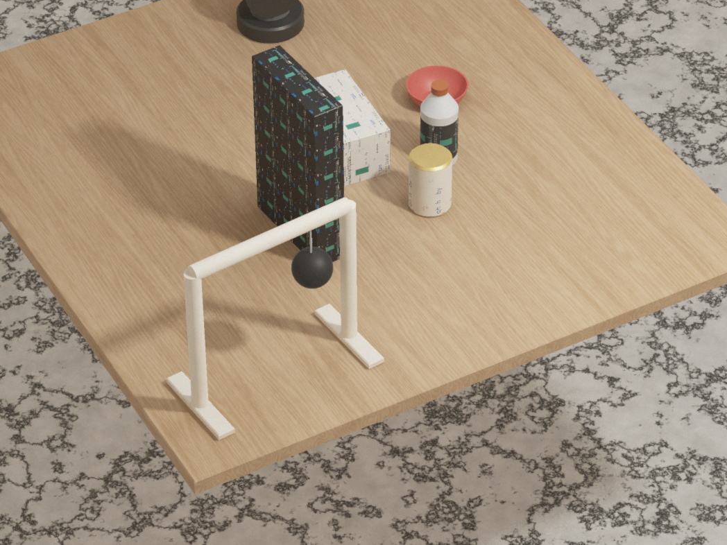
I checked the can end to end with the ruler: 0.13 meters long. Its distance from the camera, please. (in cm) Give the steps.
Actual span = 13.0 cm (as stated)
Opposite edges: (430, 143), (430, 216)
Span in pixels = 216 - 143 = 73 px
Focal length ≈ 2830 px
Depth = focal length * actual span / span in pixels = 2830 * 13.0 / 73 = 504.0 cm
